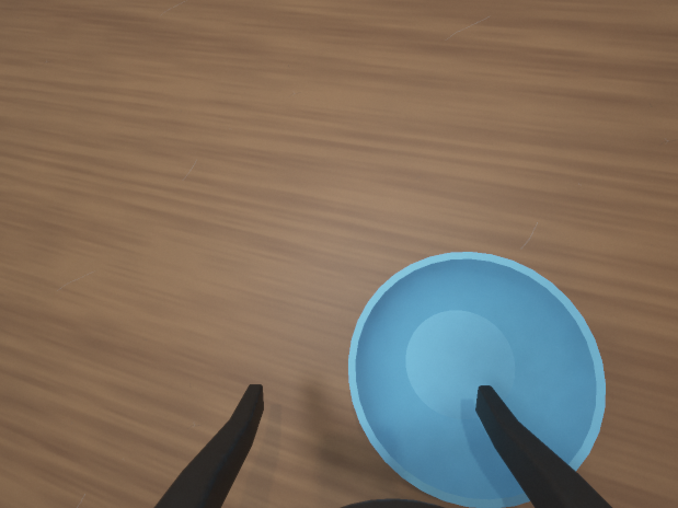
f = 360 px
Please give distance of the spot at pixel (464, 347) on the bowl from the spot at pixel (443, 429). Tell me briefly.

~1.5 inches

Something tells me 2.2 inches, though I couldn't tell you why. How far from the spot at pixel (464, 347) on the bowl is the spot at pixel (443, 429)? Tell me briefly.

Approximately 1.5 inches.

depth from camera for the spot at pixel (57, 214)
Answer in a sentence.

The depth is 9.4 inches.

